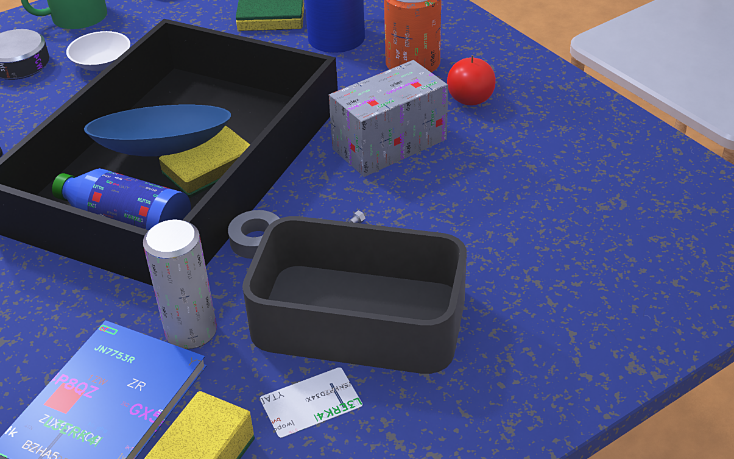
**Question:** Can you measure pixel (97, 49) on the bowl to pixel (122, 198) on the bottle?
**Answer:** 42.6 cm.

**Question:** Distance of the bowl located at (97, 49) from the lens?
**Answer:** 145.9 cm.

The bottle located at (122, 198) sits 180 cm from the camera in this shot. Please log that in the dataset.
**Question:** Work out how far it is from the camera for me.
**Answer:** 180 cm.

